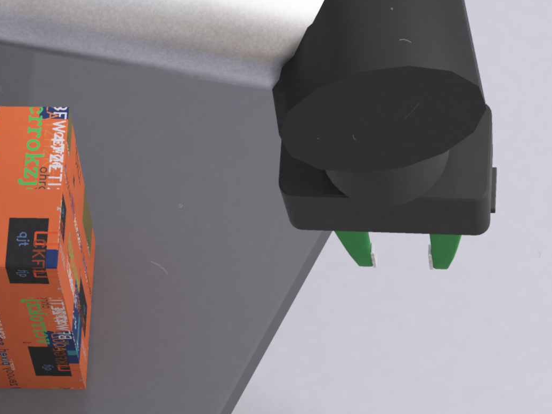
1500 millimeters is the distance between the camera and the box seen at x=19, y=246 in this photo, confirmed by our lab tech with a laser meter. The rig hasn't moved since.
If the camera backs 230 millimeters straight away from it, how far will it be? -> That would be 1730 millimeters.
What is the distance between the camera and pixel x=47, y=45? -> The depth is 1001 millimeters.
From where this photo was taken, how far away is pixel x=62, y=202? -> Depth: 1521 millimeters.
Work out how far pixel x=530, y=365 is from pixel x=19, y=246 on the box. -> Straight line: 1230 millimeters.
